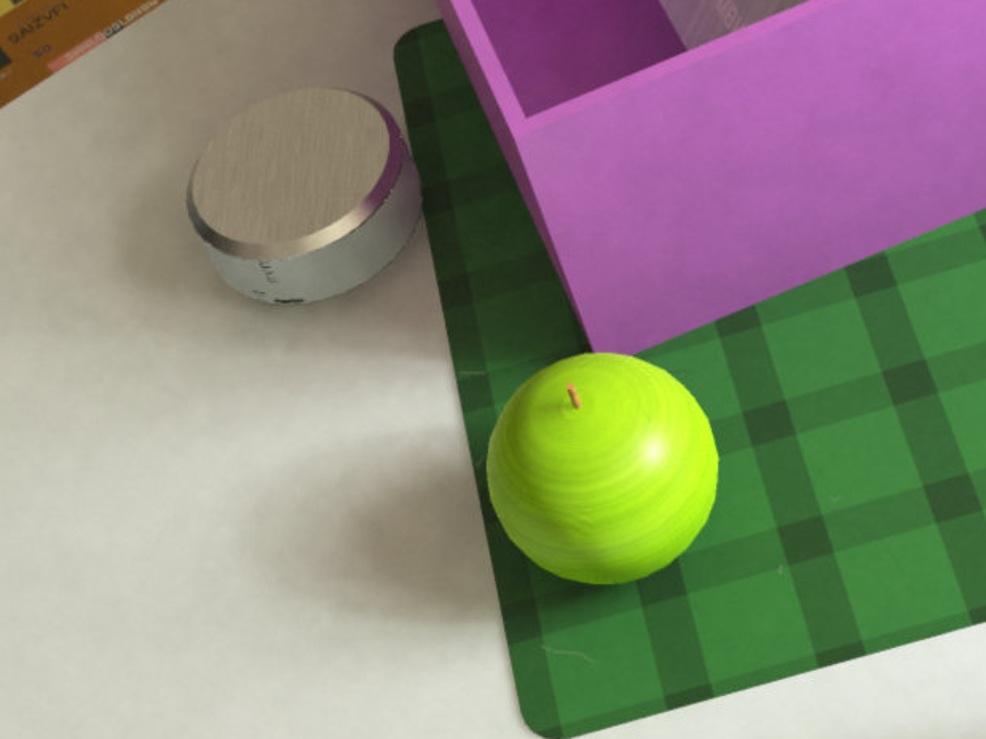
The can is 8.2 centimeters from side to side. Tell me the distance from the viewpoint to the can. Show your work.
Real size ≈ 8.2 cm, as given
Edges: (205, 246), (406, 145)
Size in the image = √((406 - 205)² + (246 - 145)²) = 225 px
Focal length ≈ 2360 px
Distance = focal length × real size / size in the image = 2360 × 8.2 / 225 = 86.0 cm
